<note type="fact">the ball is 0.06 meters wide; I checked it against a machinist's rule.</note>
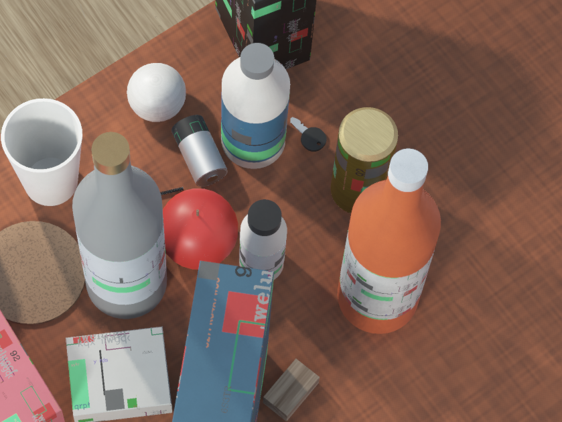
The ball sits 1.91 meters from the camera.
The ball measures 0.06 meters across.
